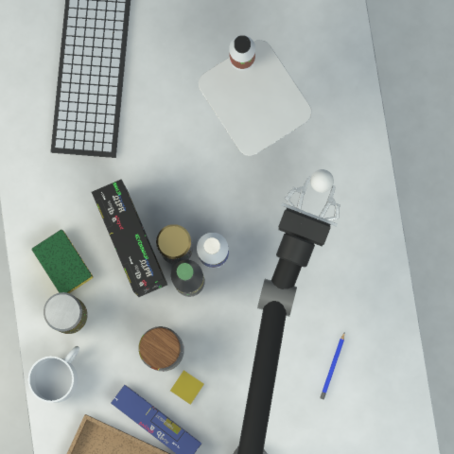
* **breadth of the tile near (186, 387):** 0.05 meters
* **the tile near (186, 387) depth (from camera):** 3.05 meters
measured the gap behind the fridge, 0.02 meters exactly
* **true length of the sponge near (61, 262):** 0.11 meters
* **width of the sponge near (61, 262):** 0.07 meters
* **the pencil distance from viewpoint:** 3.04 meters
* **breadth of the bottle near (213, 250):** 0.06 meters
